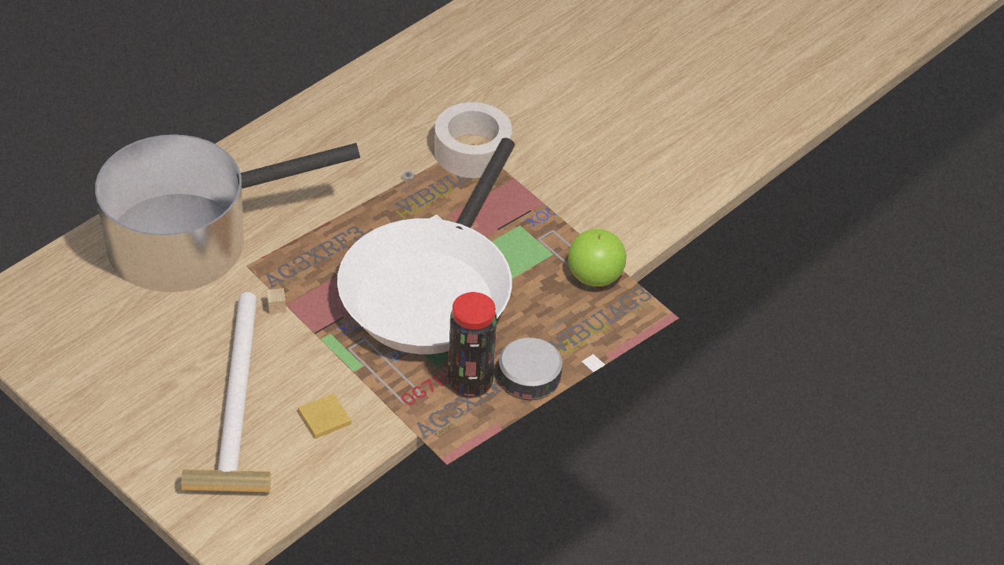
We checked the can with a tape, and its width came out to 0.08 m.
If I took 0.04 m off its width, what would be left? That would be 0.04 m.
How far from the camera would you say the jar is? It's 2.37 m away.
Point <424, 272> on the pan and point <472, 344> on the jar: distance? 0.24 m
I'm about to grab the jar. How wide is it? 0.05 m wide.
